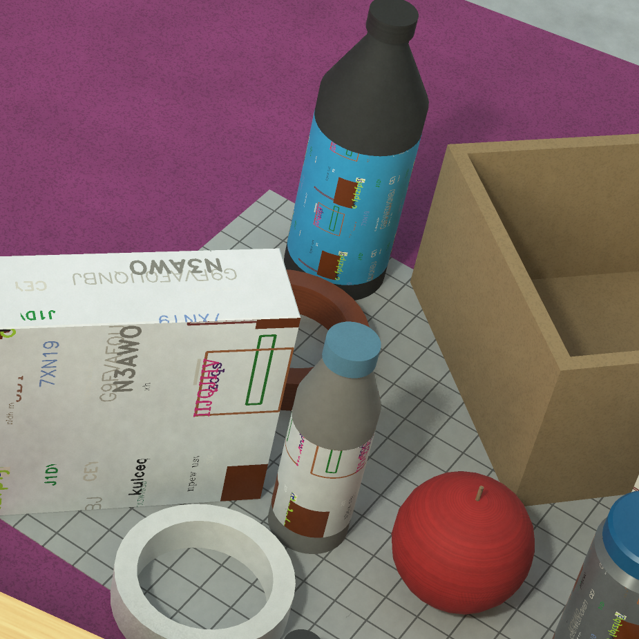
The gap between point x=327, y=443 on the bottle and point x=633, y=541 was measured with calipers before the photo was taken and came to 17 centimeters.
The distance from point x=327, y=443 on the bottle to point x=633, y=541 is 17 centimeters.
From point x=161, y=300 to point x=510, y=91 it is 52 centimeters.
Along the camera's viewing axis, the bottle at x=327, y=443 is 105 centimeters out.
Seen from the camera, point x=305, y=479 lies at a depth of 108 centimeters.
